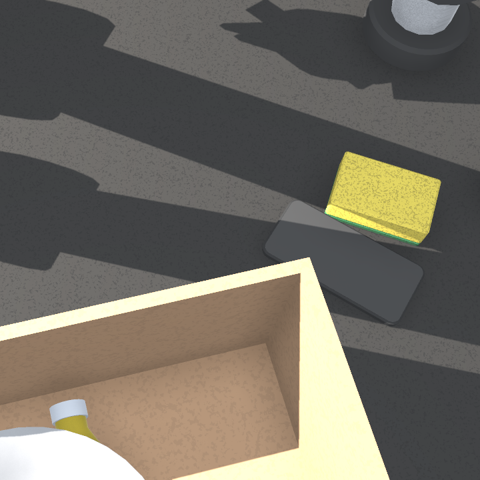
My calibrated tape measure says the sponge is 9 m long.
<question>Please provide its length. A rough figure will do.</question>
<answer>That 9 m doesn't fit this picture. I'd estimate 9 centimeters.</answer>
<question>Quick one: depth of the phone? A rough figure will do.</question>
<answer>75 centimeters</answer>
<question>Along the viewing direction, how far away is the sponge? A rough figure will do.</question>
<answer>75 centimeters</answer>
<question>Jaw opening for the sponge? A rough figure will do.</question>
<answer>7 centimeters</answer>
